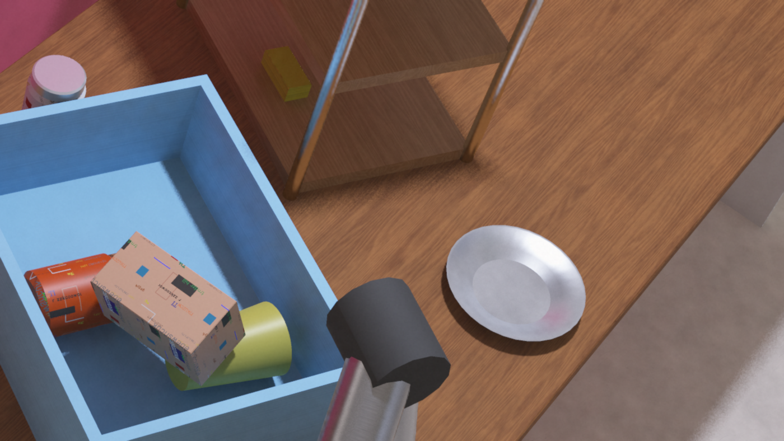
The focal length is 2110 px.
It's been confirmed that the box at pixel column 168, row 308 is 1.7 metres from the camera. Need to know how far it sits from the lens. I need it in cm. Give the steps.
Distance ≈ 170.0 cm (your figure)
No estimate is needed, so the answer is 170.0 cm.
